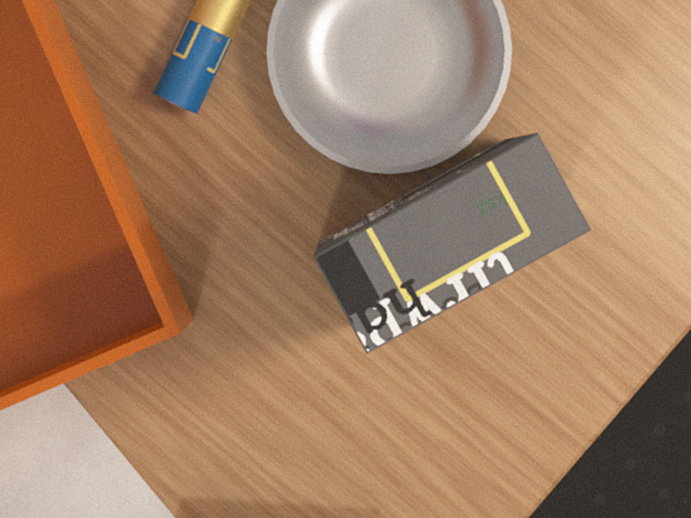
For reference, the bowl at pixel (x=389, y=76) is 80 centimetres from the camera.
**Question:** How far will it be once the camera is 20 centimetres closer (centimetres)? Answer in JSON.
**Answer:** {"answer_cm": 60}

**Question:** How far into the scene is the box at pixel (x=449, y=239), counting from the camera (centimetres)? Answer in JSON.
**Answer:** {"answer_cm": 66.3}

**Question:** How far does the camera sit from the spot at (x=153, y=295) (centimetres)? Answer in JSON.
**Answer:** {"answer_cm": 74}

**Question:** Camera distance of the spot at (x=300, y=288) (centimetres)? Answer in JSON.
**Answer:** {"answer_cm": 80.7}

